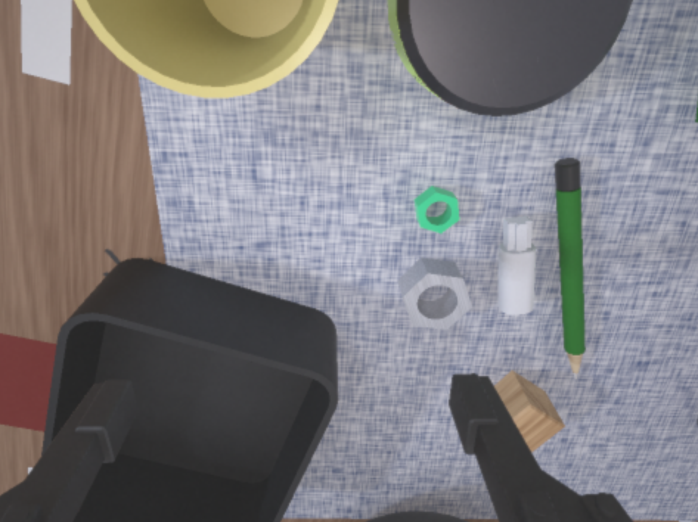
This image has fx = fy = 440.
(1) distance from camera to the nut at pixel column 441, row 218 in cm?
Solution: 22.3
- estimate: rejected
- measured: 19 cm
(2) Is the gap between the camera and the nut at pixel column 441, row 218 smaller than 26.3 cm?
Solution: yep
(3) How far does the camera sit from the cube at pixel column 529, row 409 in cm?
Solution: 21.7
